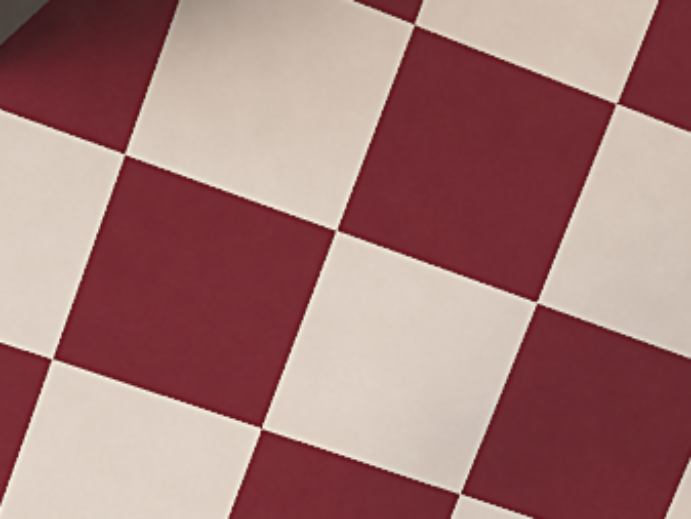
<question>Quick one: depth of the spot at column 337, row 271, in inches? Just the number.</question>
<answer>7.5</answer>
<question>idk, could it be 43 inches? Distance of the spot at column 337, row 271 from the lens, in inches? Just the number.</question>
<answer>7.5</answer>
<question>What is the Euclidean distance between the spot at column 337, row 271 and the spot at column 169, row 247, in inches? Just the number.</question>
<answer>1.1</answer>
